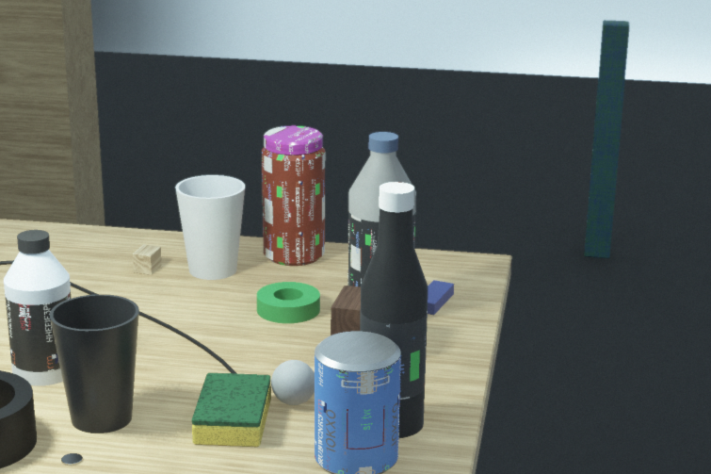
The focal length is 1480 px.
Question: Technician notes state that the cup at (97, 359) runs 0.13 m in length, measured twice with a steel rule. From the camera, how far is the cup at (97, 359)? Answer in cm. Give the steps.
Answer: Physical size = 13.0 cm (given)
Edge pixels: (94, 294), (94, 433)
Size in pixels = 433 - 294 = 139 px
Depth = focal length × physical size / size in pixels = 1480 × 13.0 / 139 = 138.4 cm
